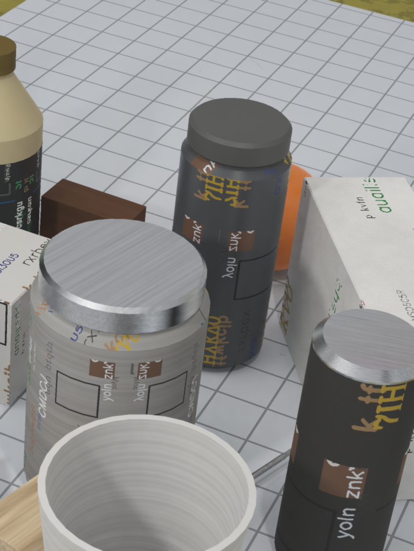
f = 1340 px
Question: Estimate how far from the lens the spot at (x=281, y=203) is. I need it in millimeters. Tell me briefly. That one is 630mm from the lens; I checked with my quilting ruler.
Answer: The spot at (x=281, y=203) has a depth from the camera of 630mm.

